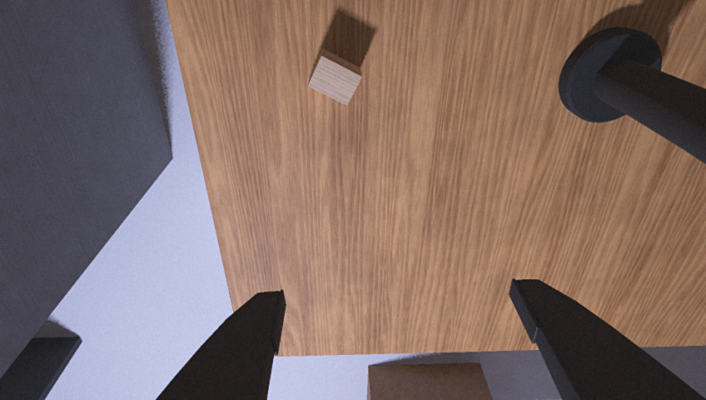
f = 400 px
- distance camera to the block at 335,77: 367 millimetres.
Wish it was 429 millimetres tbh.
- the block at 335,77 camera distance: 367 millimetres.
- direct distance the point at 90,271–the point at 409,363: 1348 millimetres.
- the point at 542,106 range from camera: 422 millimetres.
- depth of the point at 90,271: 1461 millimetres.
